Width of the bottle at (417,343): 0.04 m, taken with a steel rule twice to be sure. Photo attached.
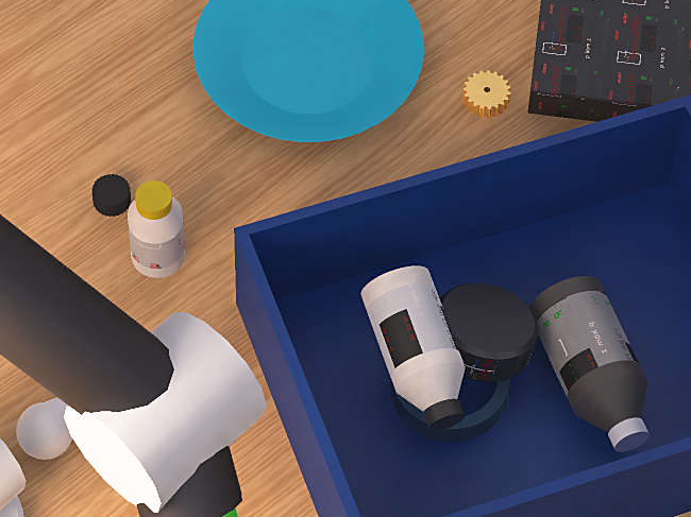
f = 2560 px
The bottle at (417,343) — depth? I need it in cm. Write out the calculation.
True size ≈ 4.0 cm (your figure)
Endpoints: (386, 361), (453, 336)
Size in pixels = √((453 - 386)² + (361 - 336)²) = 72 px
Distance = focal length × true size / size in pixels = 2560 × 4.0 / 72 = 142.2 cm
